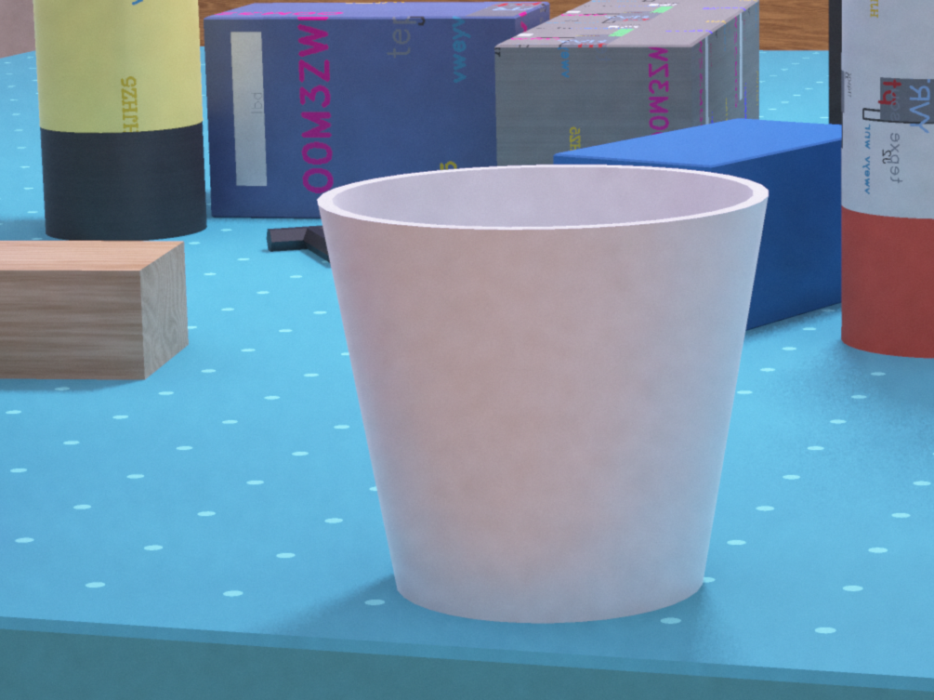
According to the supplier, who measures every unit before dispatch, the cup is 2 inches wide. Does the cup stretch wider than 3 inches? no
